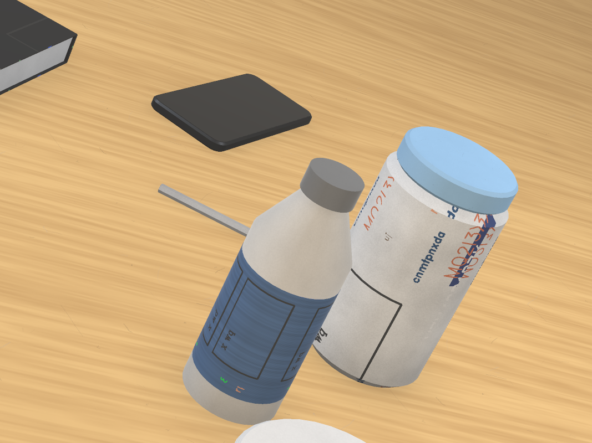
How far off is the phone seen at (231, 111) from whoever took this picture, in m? roughly 1.07 m
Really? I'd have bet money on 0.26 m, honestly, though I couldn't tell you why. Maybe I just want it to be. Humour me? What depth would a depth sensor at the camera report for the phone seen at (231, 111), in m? roughly 1.07 m
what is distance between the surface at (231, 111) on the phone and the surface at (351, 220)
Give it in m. roughly 0.132 m
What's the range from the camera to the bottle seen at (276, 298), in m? roughly 0.713 m
